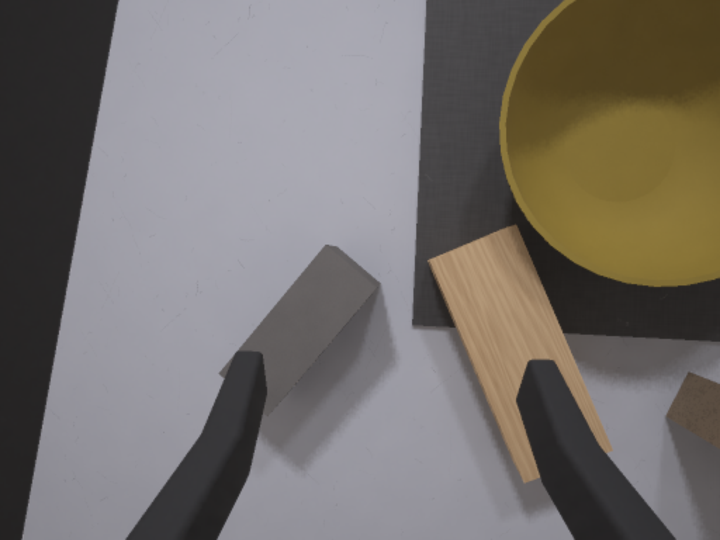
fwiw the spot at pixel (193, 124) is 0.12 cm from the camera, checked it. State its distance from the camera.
That 0.12 cm doesn't fit this picture. I'd estimate 30.2 cm.

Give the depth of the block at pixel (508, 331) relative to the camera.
25.7 cm

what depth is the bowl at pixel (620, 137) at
27.2 cm

